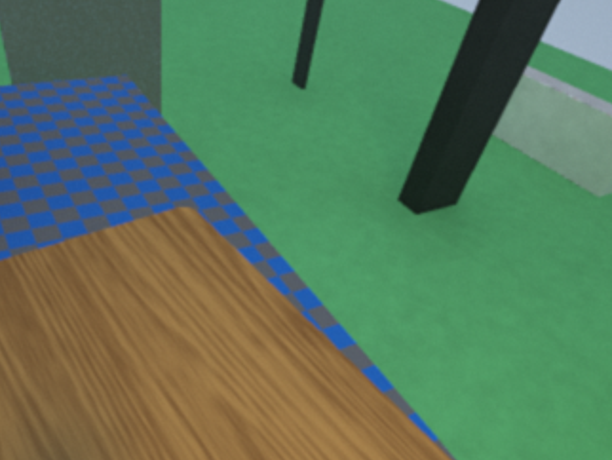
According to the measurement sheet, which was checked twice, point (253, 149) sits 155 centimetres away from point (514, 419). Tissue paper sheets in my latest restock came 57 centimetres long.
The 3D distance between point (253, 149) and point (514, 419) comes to 155 centimetres.
